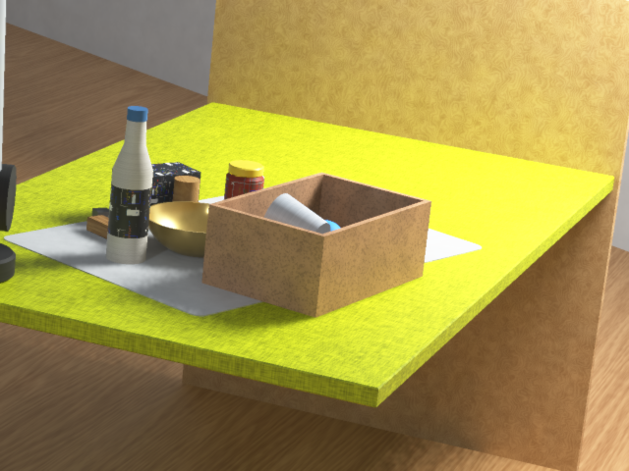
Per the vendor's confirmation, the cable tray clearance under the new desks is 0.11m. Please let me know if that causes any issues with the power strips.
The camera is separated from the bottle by 3.08m.
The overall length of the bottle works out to 0.24m.
